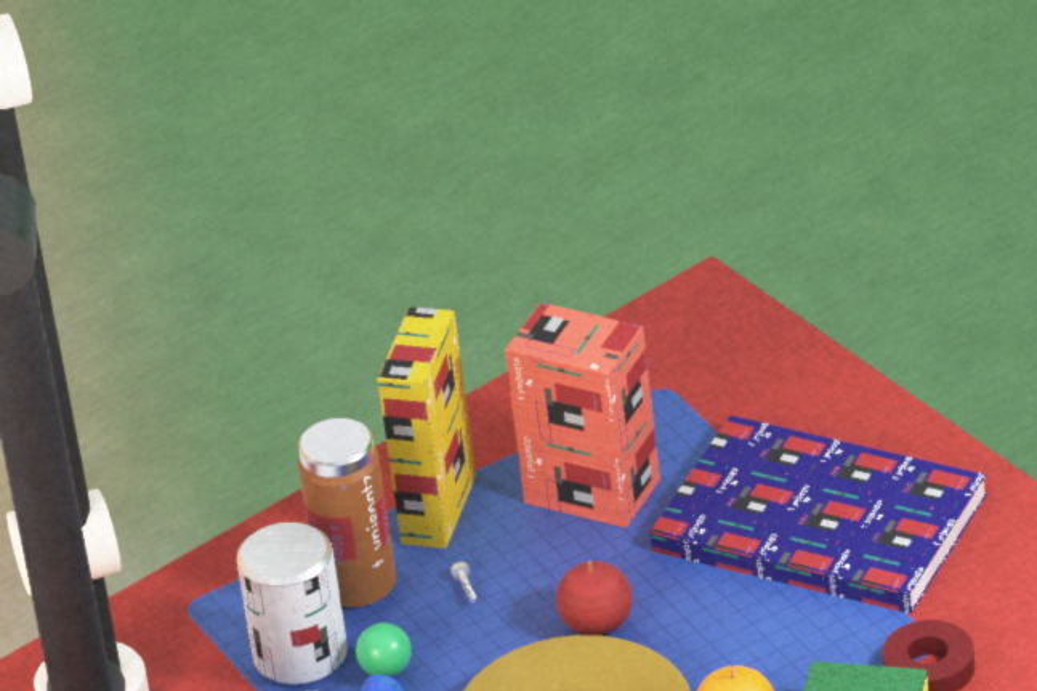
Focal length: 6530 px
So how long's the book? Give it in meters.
0.23
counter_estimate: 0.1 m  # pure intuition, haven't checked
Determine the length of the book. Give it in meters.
0.23
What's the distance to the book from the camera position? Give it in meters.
5.16
